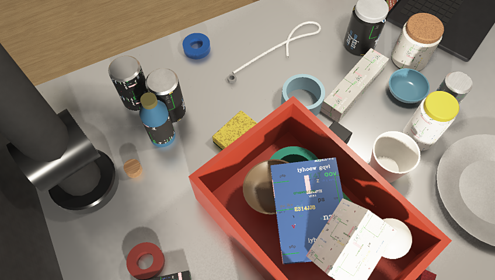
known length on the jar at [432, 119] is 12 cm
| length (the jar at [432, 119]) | 12 cm |
